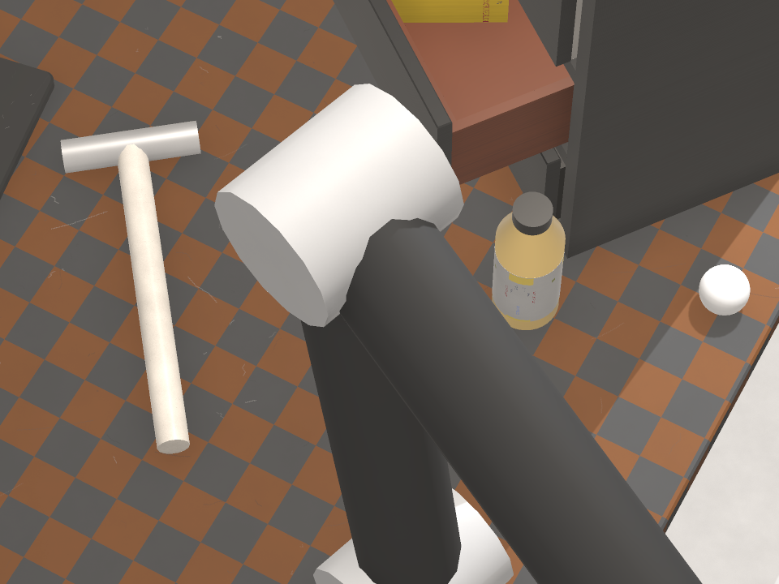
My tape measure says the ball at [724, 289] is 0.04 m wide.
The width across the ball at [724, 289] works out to 0.04 m.
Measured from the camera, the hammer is 2.2 m away.
